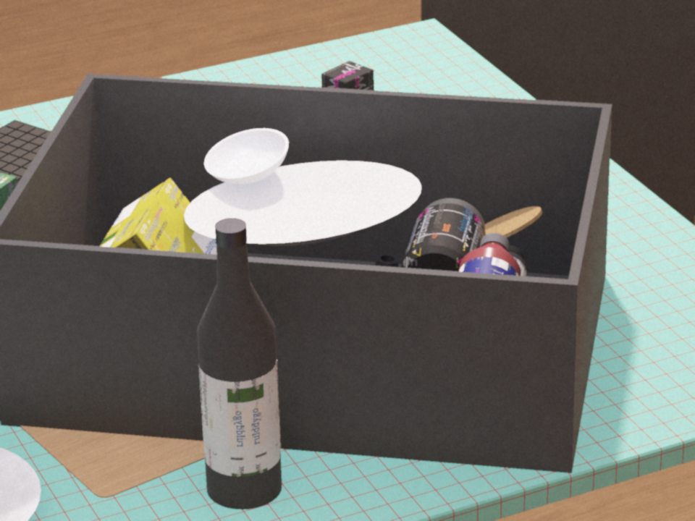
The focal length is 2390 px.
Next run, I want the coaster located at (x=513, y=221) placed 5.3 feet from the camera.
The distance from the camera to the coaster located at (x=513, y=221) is 8.7 feet.
